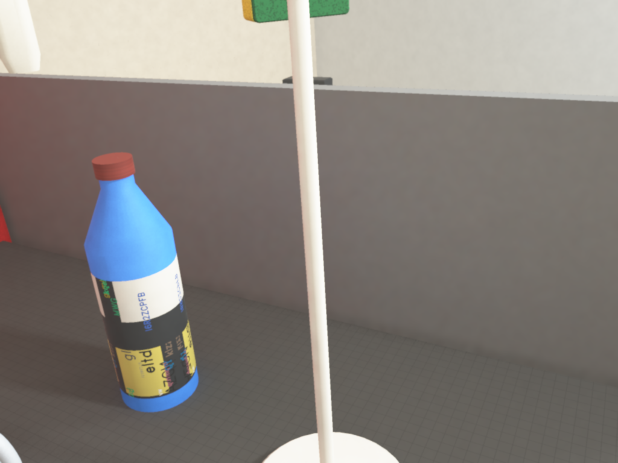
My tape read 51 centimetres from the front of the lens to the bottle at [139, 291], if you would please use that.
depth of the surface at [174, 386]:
56 centimetres
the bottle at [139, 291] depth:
51 centimetres
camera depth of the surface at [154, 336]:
53 centimetres
